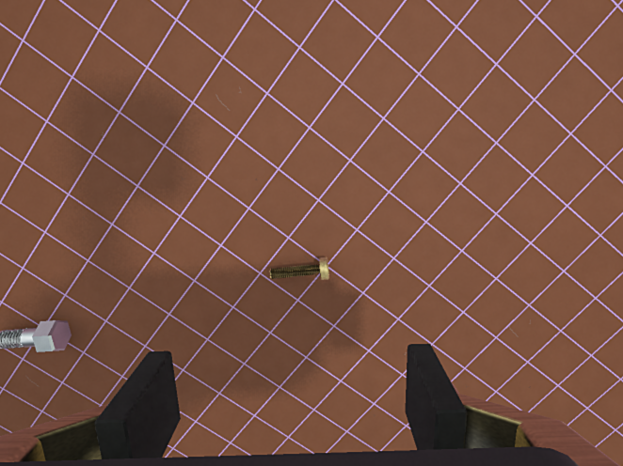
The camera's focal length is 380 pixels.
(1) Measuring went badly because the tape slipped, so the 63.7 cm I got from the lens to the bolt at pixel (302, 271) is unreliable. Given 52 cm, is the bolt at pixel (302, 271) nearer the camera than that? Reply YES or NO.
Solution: YES
